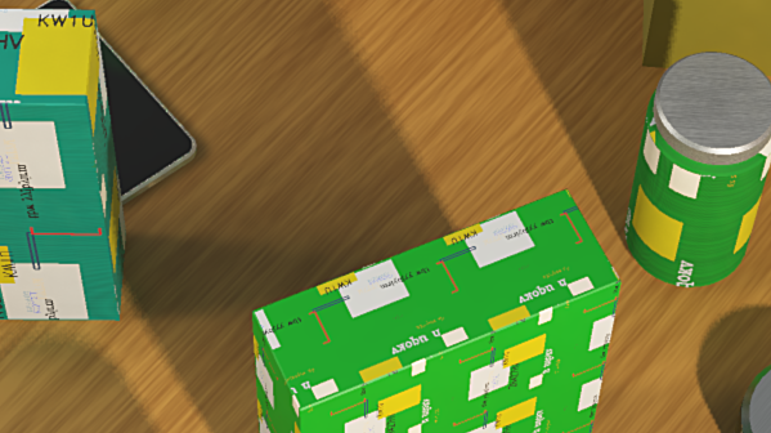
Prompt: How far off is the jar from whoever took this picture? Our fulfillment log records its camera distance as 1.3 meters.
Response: 1.3 meters

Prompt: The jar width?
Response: 0.07 meters

